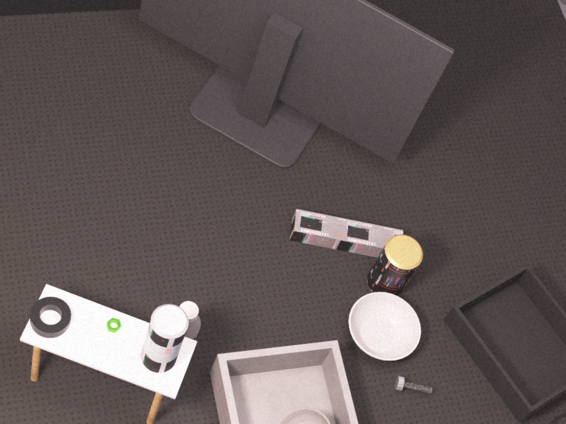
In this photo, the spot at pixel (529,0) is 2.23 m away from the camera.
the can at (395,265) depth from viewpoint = 1.77 m
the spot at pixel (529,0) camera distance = 2.23 m
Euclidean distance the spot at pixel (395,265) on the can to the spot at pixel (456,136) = 0.36 m
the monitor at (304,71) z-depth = 1.84 m
